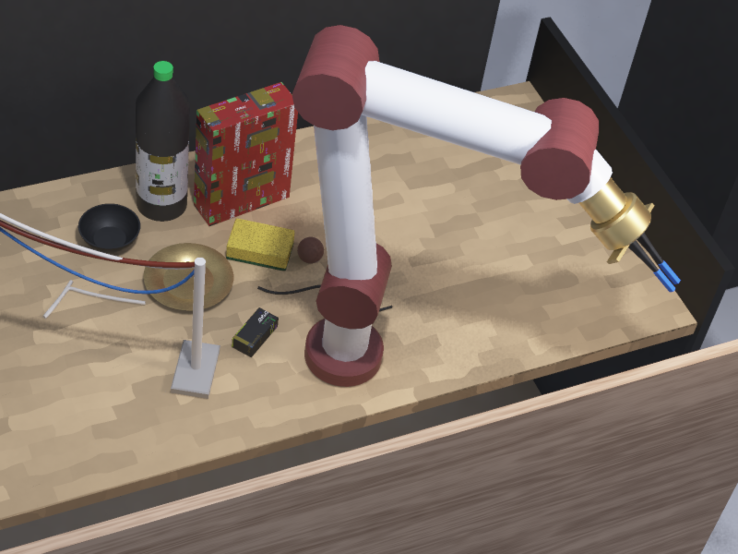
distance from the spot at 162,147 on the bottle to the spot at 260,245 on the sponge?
About 23 cm
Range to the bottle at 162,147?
About 249 cm
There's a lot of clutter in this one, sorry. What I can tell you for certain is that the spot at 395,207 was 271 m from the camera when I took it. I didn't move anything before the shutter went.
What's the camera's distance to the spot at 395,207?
Roughly 271 cm. The 271 m figure must have the wrong number or unit.
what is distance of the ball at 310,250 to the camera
About 256 cm
